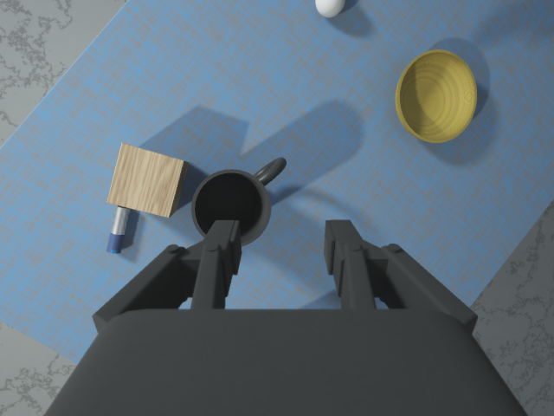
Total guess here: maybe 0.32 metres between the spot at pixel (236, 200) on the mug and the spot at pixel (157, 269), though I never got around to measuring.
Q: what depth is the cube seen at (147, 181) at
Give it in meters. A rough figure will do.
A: 0.28
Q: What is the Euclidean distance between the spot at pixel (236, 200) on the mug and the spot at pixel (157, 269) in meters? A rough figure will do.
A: 0.25
